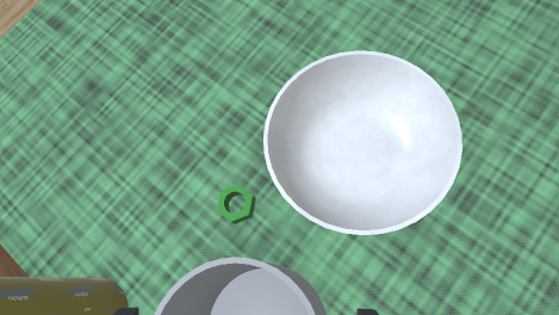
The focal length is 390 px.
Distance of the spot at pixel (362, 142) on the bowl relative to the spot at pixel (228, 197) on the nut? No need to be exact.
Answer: ~11 centimetres
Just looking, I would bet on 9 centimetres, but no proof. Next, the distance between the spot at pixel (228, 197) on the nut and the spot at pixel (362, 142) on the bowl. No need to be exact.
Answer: ~11 centimetres
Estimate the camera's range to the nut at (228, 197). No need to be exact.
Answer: ~31 centimetres
